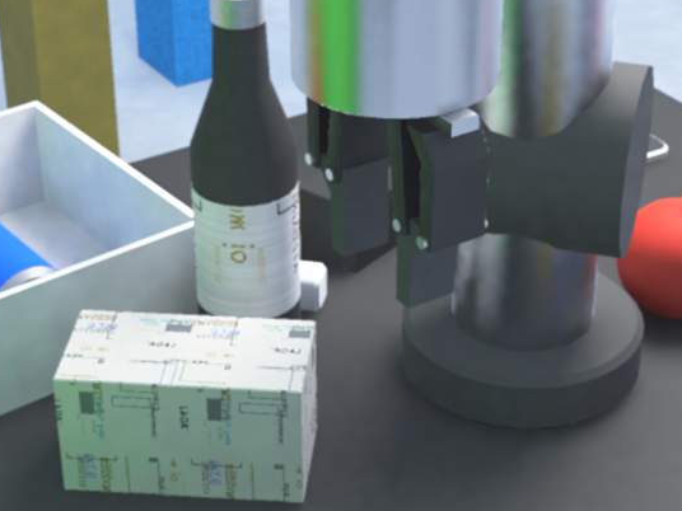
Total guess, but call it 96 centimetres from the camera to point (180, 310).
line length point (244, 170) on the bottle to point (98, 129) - 165 centimetres.
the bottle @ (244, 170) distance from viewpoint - 94 centimetres.
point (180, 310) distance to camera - 104 centimetres.
